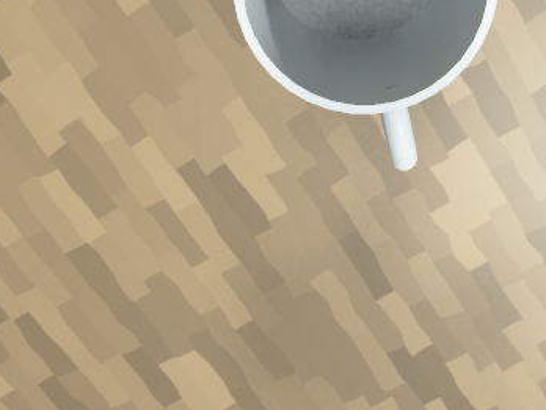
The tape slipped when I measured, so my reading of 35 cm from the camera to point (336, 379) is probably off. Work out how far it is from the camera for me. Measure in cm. 43.6
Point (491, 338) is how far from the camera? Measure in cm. 42.2
